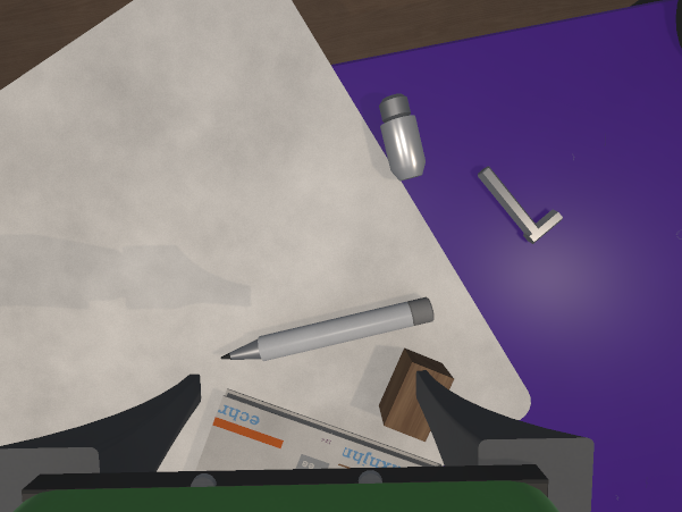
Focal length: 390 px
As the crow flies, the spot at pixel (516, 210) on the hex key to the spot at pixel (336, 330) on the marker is 13.2 centimeters.
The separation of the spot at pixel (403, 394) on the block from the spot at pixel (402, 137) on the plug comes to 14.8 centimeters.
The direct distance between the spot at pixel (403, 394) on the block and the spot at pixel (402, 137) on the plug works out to 14.8 centimeters.
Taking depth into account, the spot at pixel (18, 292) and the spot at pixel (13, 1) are 116.5 centimeters apart.
